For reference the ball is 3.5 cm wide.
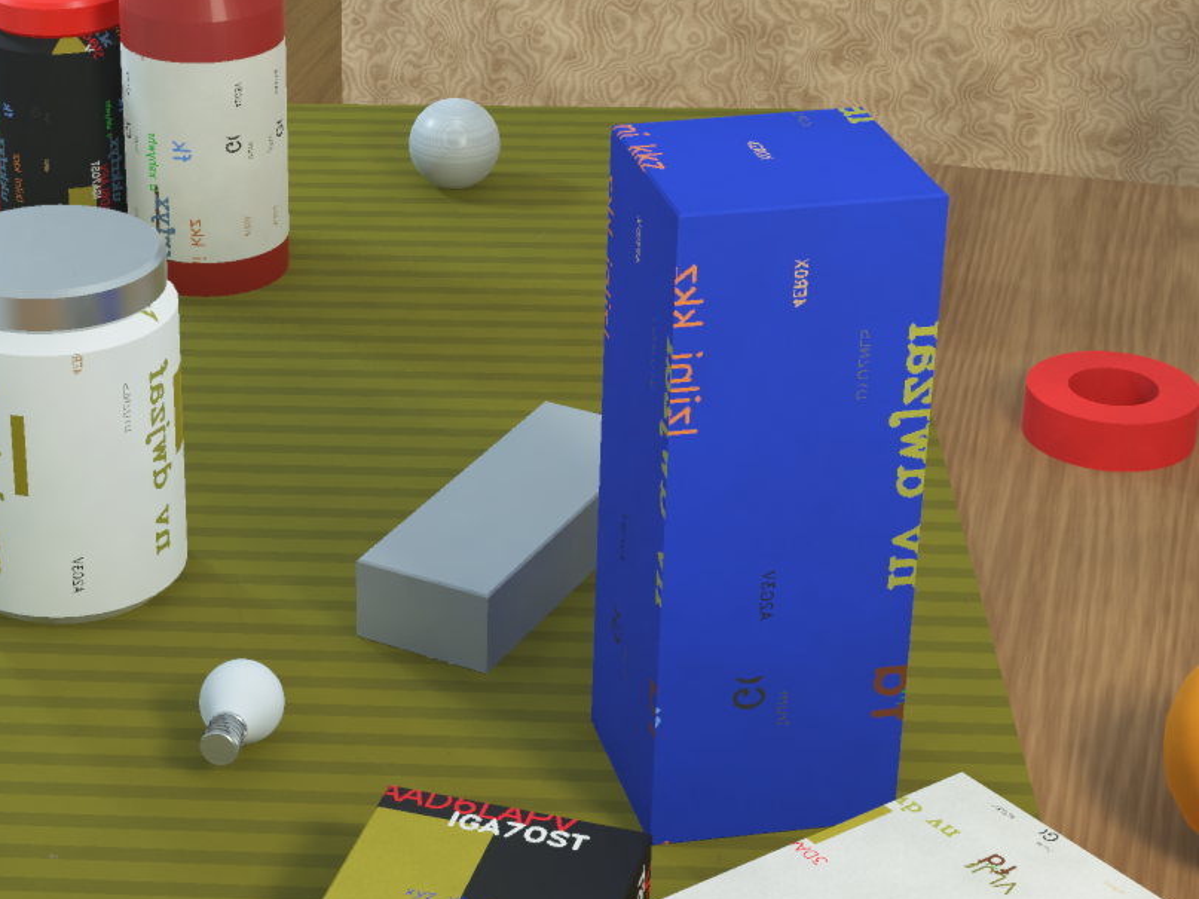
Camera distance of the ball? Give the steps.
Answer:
Physical size: about 3.5 cm (given)
Endpoints: (410, 143), (498, 143)
Apparent size = 498 - 410 = 88 px
Focal length: about 2930 px
Depth = focal length * physical size / apparent size = 2930 * 3.5 / 88 = 116.5 cm
